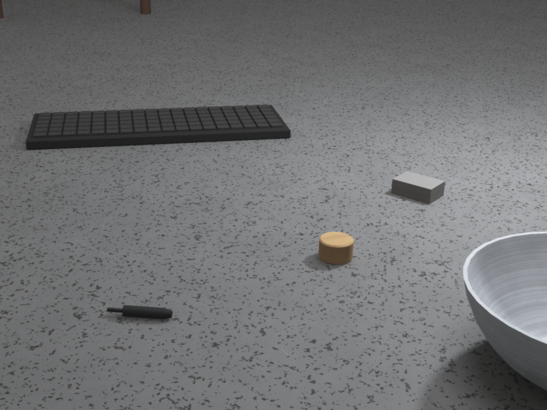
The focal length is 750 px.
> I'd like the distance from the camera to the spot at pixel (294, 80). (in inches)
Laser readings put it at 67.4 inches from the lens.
Measured from the camera, the spot at pixel (294, 80) is 67.4 inches away.
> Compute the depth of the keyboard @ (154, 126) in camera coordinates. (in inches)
Seen from the camera, the keyboard @ (154, 126) lies at a depth of 51 inches.
